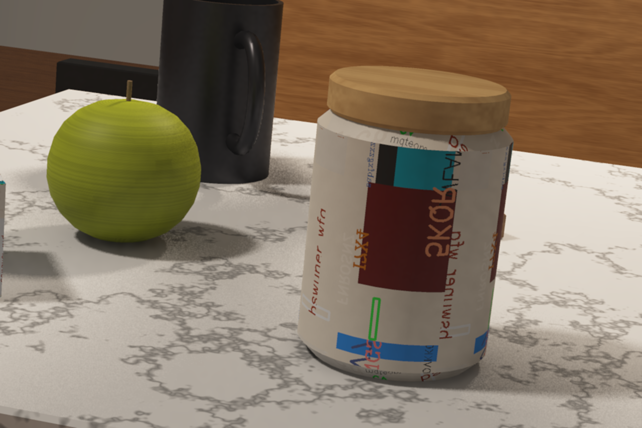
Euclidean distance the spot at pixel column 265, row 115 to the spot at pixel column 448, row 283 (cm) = 34.1
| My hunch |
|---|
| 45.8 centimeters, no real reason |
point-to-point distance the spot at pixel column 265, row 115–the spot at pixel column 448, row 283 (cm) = 34.1
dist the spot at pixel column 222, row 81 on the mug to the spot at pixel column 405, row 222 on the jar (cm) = 32.9
